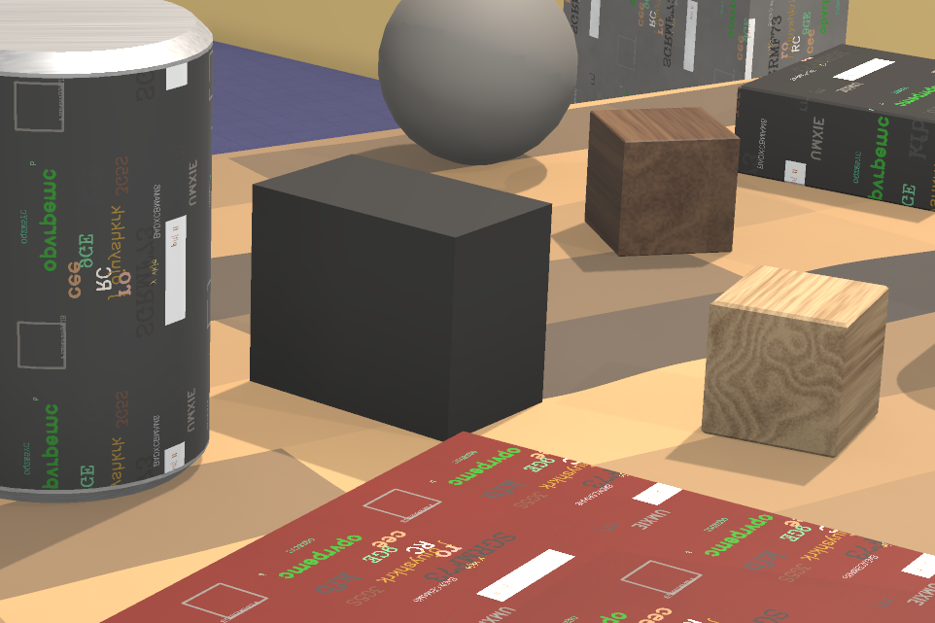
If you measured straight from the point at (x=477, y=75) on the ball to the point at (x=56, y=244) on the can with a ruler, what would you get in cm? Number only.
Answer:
30.1
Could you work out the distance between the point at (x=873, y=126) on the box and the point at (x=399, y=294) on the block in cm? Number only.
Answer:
26.9
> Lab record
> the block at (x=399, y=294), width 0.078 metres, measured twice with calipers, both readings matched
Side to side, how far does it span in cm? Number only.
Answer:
7.8
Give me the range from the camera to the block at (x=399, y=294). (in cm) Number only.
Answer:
74.5
